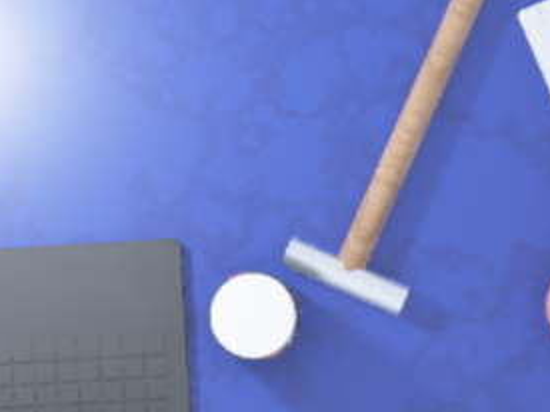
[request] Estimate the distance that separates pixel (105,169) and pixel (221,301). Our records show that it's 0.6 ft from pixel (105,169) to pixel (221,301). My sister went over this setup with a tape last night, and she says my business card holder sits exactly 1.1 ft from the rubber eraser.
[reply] 0.6 ft
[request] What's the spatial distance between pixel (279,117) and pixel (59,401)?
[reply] about 1 ft
